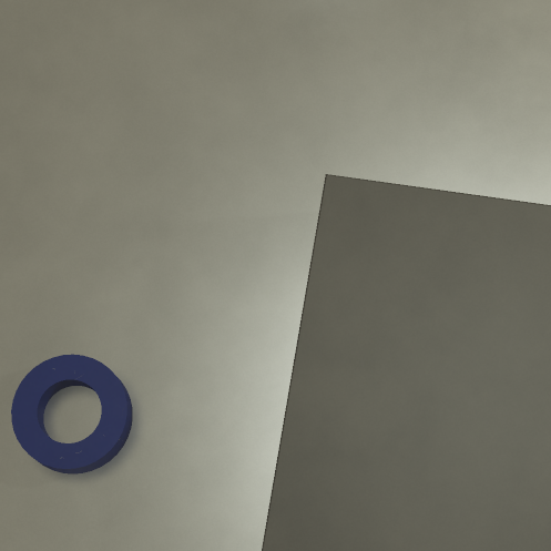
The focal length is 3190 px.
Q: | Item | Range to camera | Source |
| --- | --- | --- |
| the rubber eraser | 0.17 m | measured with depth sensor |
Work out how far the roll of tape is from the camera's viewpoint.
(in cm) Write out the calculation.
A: Real size ≈ 6.0 cm
Edge pixels: (25, 378), (120, 449)
Size in the image = sqrt((120 - 25)^2 + (449 - 378)^2) = 119 px
Depth = focal length * real size / size in the image = 3190 * 6.0 / 119 = 160.8 cm
